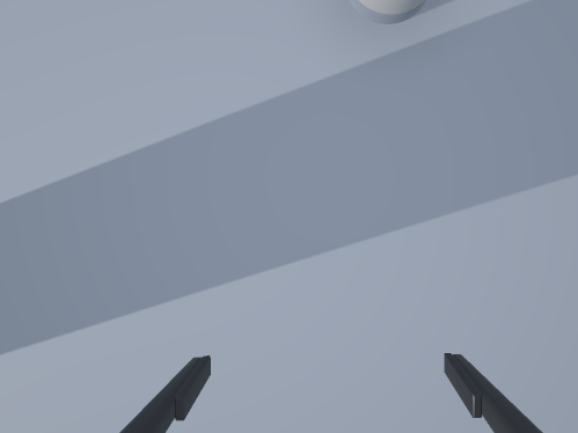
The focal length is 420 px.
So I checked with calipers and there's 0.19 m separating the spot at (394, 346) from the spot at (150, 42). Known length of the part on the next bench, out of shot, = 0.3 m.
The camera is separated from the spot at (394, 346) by 0.21 m.
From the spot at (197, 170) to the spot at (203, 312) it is 0.07 m.
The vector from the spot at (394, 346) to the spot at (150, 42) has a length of 0.19 m.
